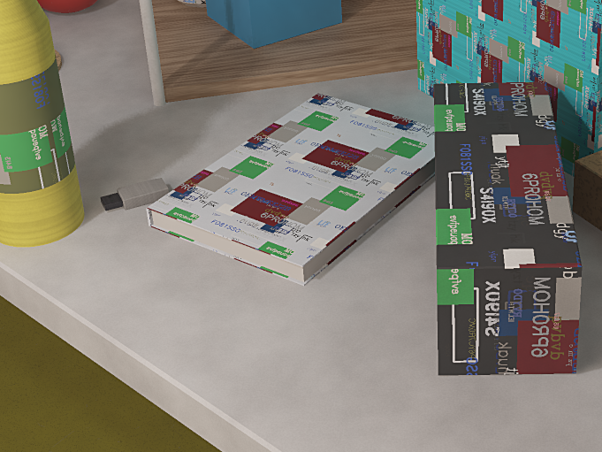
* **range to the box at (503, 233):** 66 centimeters
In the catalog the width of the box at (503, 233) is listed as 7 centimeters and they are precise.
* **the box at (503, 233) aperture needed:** 7 centimeters
